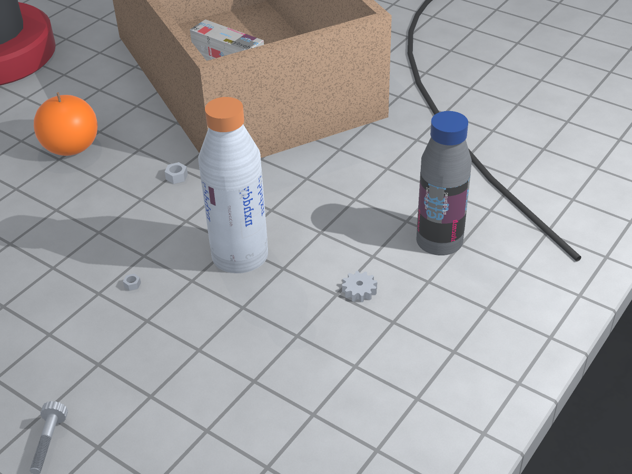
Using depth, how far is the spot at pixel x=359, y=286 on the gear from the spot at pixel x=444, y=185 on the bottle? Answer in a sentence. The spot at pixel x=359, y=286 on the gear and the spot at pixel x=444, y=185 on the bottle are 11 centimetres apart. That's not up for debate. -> The Euclidean distance from the spot at pixel x=359, y=286 on the gear to the spot at pixel x=444, y=185 on the bottle measures 11 centimetres.
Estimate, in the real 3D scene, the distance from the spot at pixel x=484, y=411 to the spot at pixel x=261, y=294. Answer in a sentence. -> Measured point to point, the spot at pixel x=484, y=411 and the spot at pixel x=261, y=294 are 21.3 centimetres apart.
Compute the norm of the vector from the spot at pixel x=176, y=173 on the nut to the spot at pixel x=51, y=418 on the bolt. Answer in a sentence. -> Between the spot at pixel x=176, y=173 on the nut and the spot at pixel x=51, y=418 on the bolt, the distance is 29.8 centimetres.
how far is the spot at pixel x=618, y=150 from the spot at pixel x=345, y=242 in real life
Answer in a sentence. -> The segment joining the spot at pixel x=345, y=242 and the spot at pixel x=618, y=150 has a length of 30.2 centimetres.
